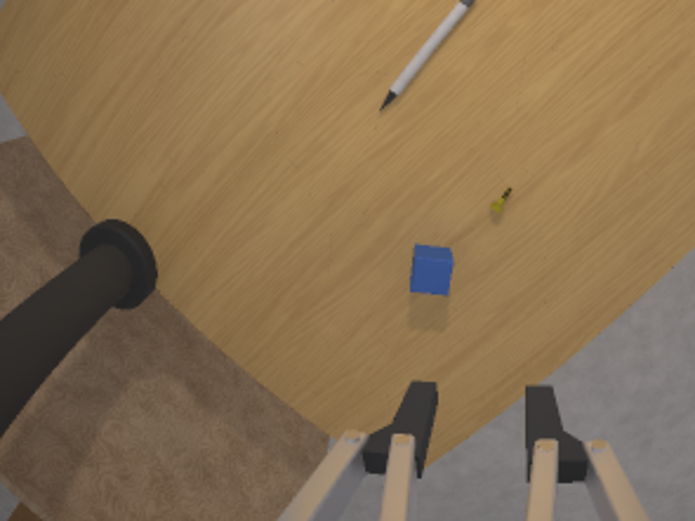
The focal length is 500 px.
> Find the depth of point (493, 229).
Looks like 0.438 m.
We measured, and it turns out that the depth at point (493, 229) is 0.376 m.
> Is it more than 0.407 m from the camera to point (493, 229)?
Nope.
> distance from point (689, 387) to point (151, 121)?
1.295 m
